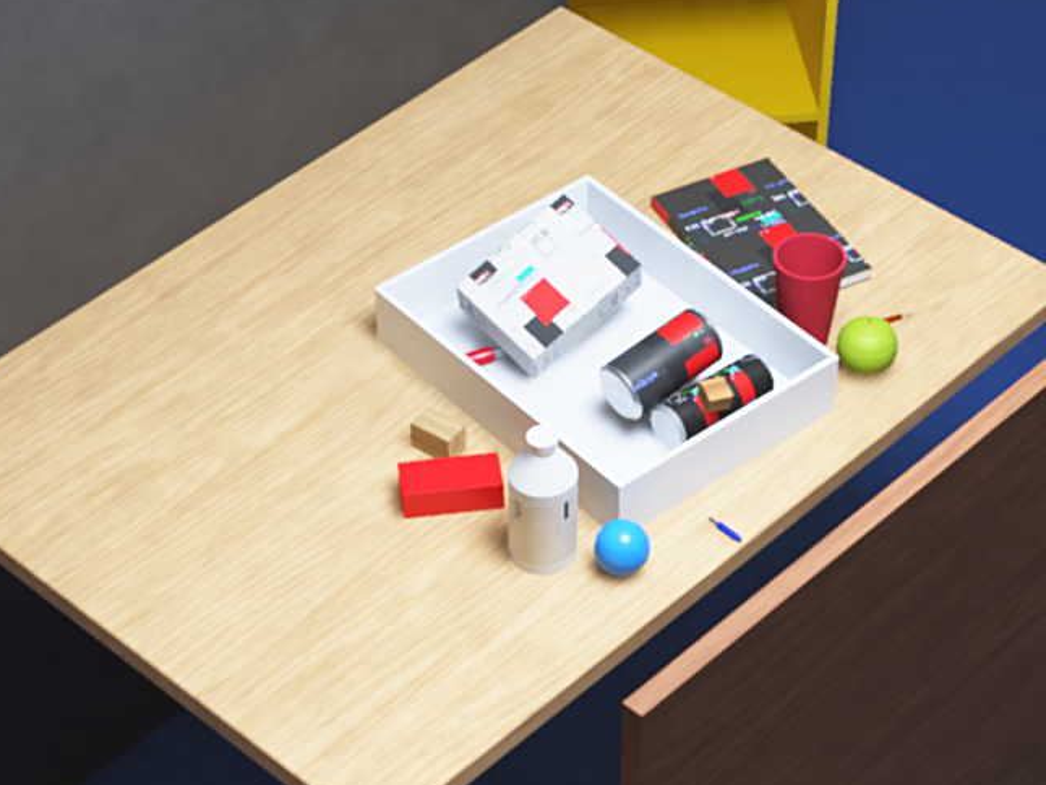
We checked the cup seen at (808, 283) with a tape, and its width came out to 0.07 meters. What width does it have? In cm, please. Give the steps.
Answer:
Physical size = 7.0 cm (as stated)
Answer: 7.0 cm
